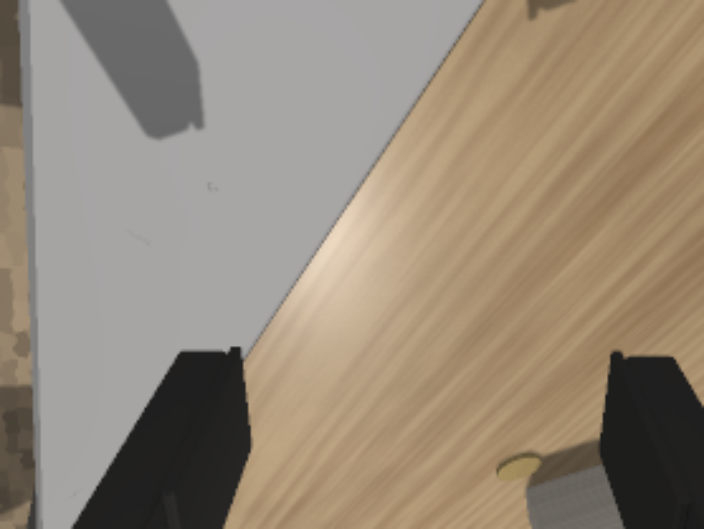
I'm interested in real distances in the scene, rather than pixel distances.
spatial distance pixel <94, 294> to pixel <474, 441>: 16 centimeters
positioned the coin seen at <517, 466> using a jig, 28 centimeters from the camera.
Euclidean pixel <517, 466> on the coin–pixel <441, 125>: 19 centimeters
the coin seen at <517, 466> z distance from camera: 28 centimeters
